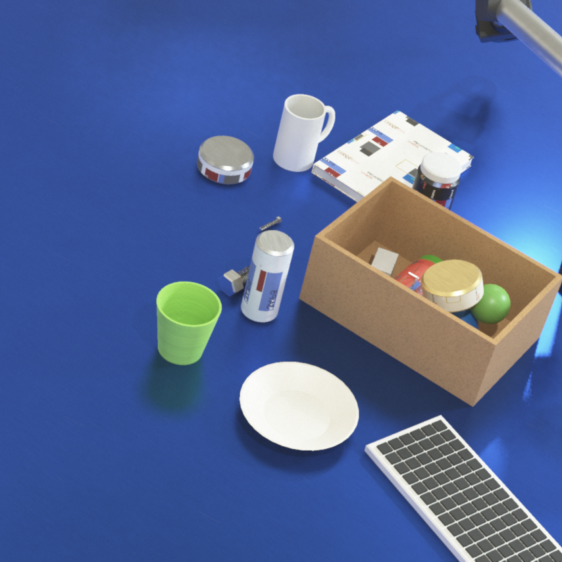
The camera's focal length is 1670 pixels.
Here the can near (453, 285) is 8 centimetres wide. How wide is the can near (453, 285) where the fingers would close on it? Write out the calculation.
Physical size ~ 8.0 cm (as stated)
There's nothing to calculate: the width is 8.0 cm.
